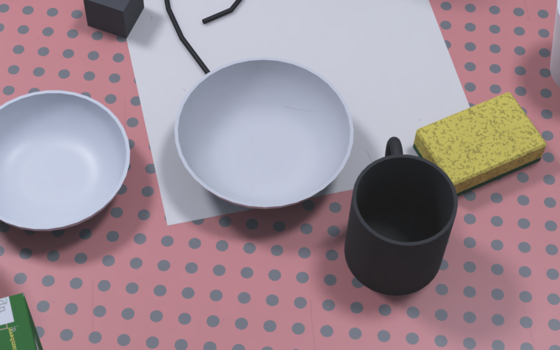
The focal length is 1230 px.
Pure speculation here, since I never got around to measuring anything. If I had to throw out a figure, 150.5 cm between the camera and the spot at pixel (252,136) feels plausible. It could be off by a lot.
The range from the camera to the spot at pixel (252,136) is 111.6 cm.
